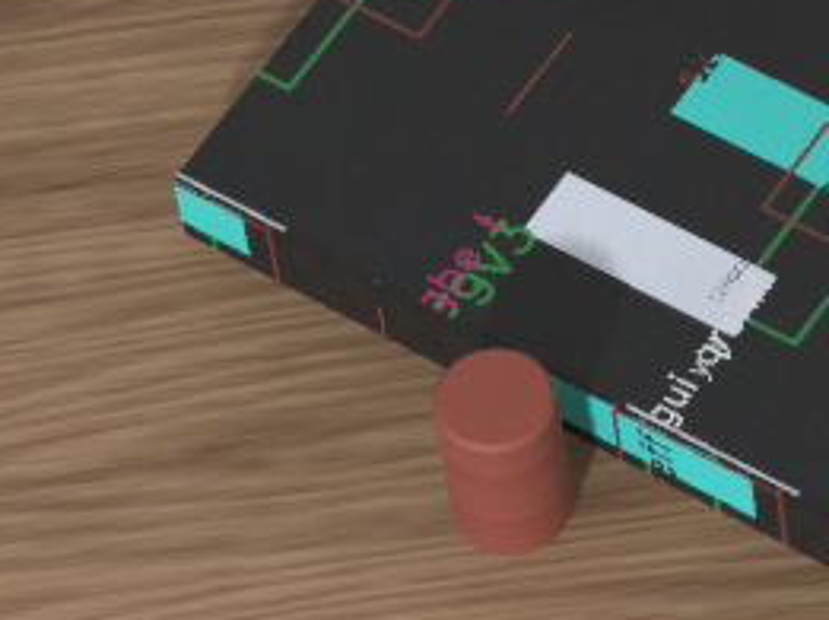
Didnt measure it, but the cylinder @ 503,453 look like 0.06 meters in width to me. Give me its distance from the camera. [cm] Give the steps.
True size ≈ 2.8 cm
Edges: (442, 462), (564, 440)
Apparent size = √((564 − 442)² + (462 − 440)²) = 124 px
Focal length ≈ 7860 px
Depth = focal length × true size / apparent size = 7860 × 2.8 / 124 = 177.5 cm
